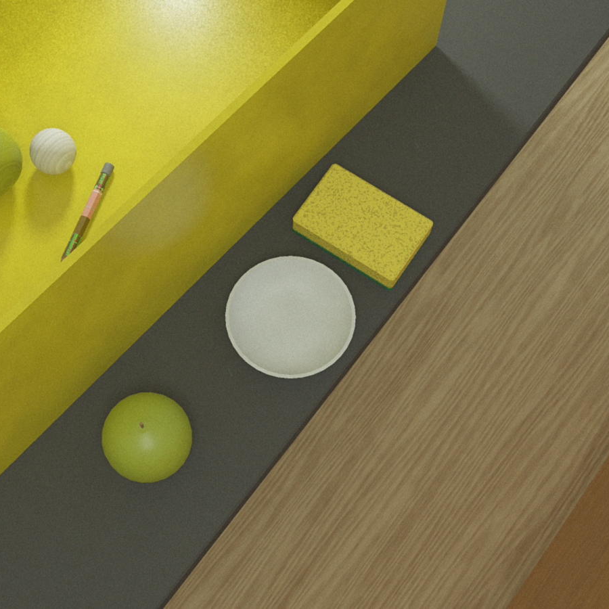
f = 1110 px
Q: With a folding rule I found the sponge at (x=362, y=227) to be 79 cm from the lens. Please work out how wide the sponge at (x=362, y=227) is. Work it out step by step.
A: Depth = 79.0 cm (given)
Opposite edges: (340, 260), (382, 191)
Apparent size = √((382 − 340)² + (260 − 191)²) = 81 px
True size = depth × apparent size / focal length = 79.0 × 81 / 1110 = 5.8 cm
